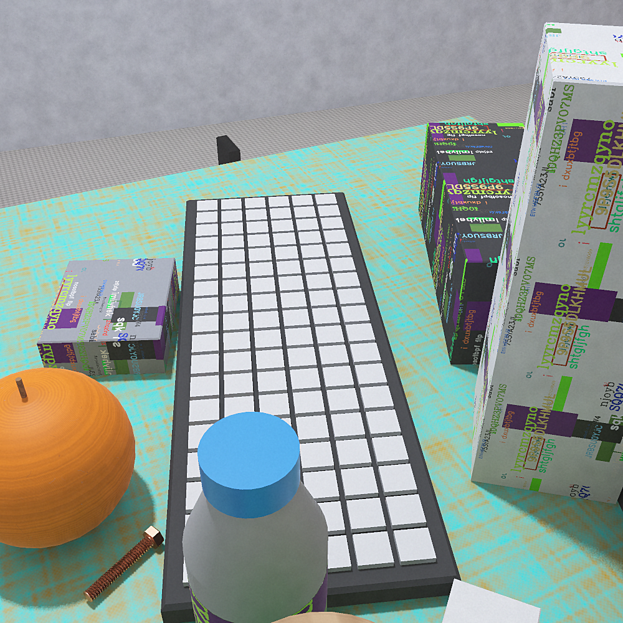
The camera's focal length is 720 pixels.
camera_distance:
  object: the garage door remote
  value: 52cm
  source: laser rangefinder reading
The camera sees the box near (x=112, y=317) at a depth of 44cm.
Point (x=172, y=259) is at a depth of 49cm.
